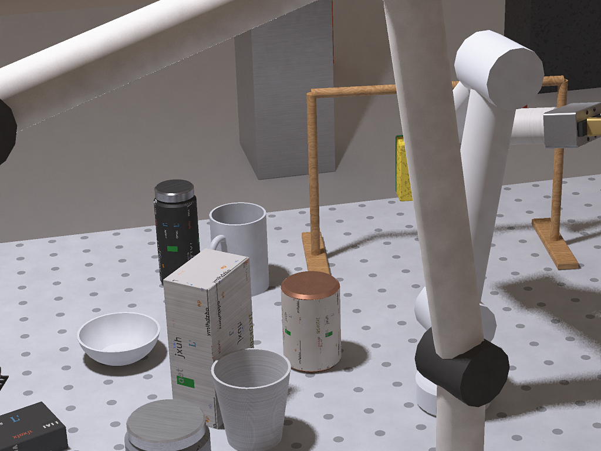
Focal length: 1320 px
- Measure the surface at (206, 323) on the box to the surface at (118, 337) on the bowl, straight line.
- ~28 centimetres
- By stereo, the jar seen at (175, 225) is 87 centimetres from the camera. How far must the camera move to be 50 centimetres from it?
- 37 centimetres
